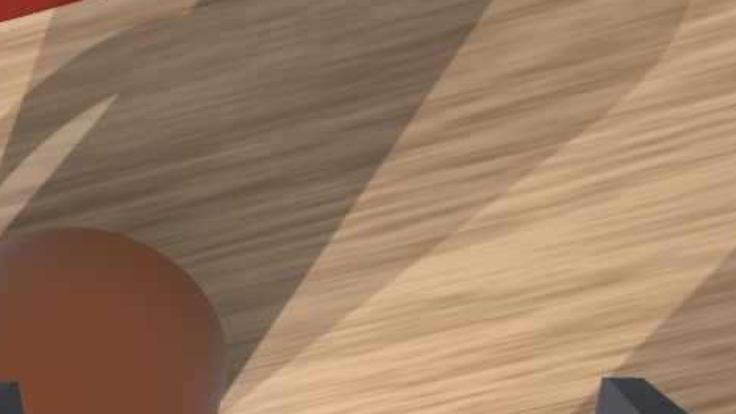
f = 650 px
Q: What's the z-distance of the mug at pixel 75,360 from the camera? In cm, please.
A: approximately 12.1 cm
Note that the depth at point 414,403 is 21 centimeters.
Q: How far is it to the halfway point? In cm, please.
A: 10.5 cm
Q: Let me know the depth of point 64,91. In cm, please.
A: approximately 17.1 cm
